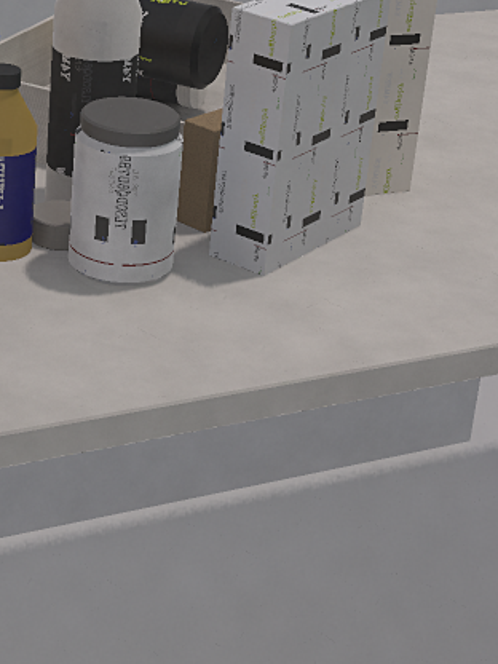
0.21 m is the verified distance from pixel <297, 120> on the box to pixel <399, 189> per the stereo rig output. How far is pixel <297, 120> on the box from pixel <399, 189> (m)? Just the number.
0.21
